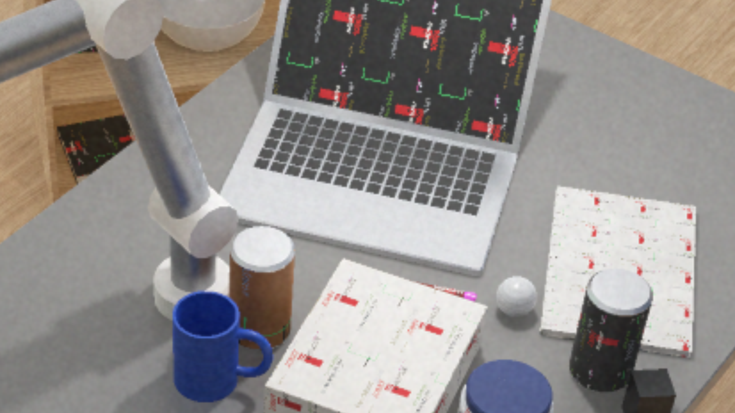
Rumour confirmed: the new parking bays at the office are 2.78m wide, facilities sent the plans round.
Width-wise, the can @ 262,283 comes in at 0.06m.
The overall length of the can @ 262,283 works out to 0.11m.
